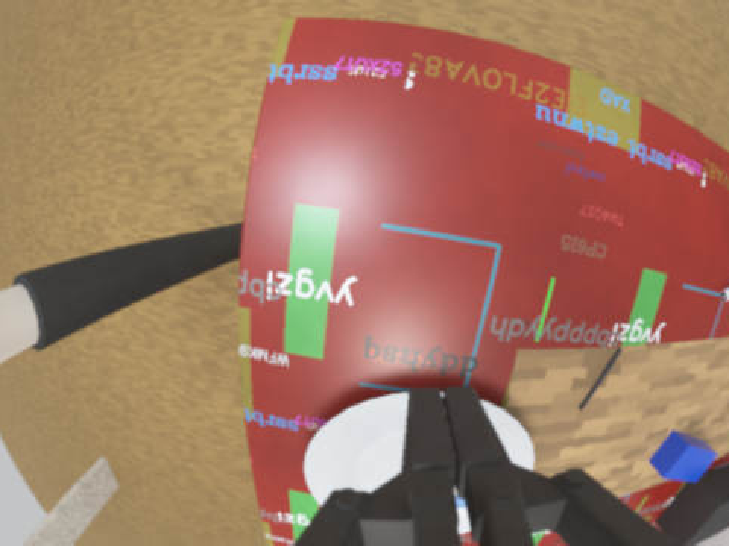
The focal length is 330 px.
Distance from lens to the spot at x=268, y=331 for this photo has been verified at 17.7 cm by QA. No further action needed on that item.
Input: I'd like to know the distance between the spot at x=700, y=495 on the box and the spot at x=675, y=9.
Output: About 122.7 cm.
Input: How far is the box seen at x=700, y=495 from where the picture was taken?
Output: About 14.9 cm.
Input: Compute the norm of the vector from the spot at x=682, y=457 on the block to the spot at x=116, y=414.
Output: About 149.3 cm.
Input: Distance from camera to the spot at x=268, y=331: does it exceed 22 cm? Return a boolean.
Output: False
